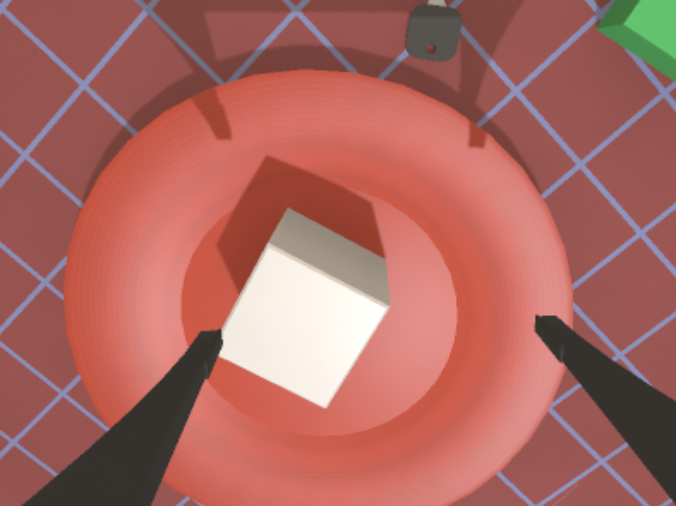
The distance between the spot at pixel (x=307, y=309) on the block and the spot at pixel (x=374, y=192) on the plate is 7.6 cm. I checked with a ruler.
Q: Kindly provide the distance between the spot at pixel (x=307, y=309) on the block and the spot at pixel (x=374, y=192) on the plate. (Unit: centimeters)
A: The stated value is 7.6 cm.
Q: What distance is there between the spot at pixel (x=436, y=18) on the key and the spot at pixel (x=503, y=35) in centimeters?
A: 3.4 cm
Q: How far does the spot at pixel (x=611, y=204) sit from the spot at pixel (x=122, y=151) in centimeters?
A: 25.1 cm
